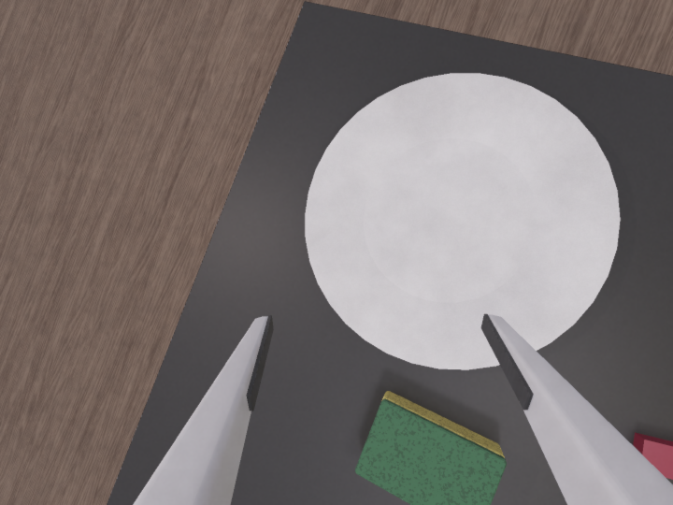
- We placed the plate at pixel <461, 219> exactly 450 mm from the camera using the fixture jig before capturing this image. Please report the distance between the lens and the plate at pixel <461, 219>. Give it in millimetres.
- 450 mm.
